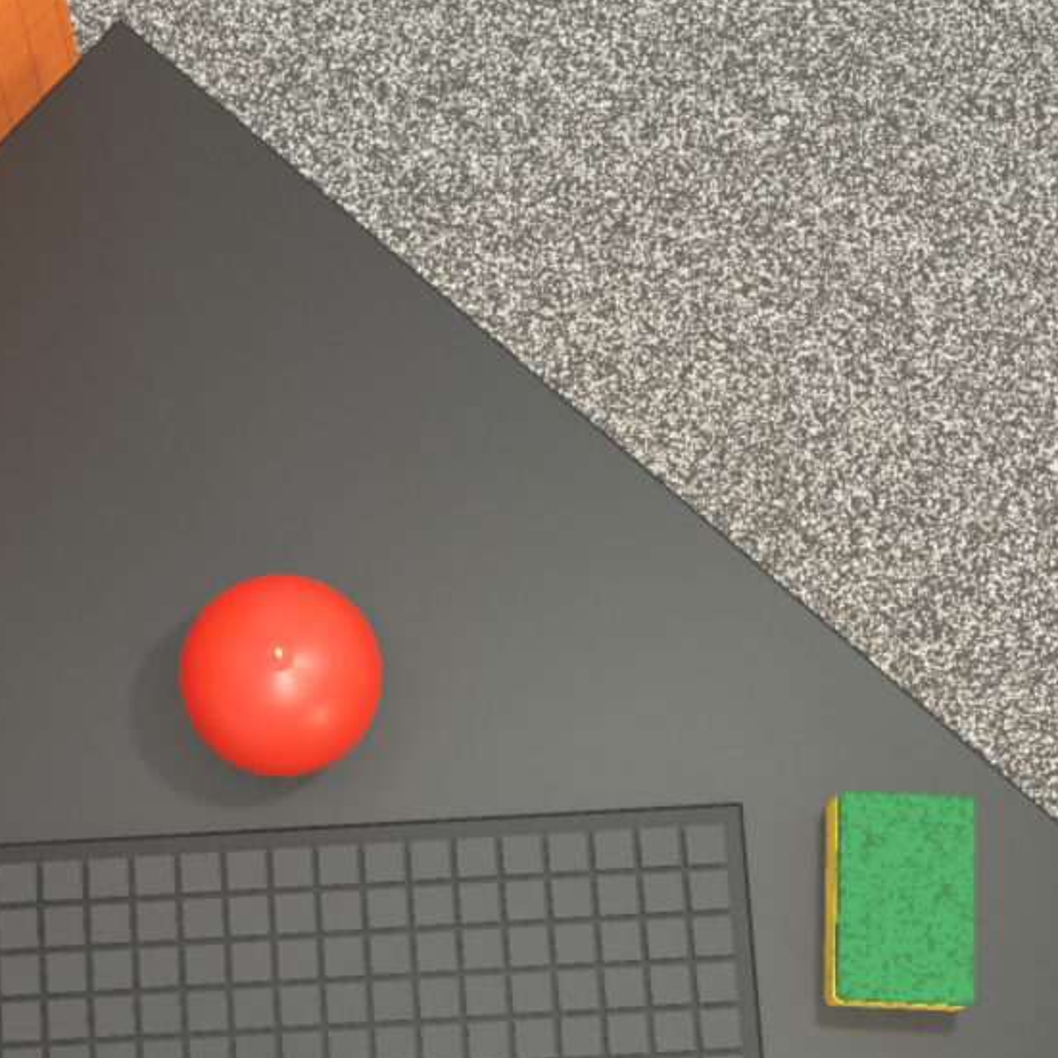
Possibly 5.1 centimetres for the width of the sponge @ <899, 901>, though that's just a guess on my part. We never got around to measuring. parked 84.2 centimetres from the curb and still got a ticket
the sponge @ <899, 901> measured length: 8.7 centimetres
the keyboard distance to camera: 114.6 centimetres
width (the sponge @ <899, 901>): 6 centimetres
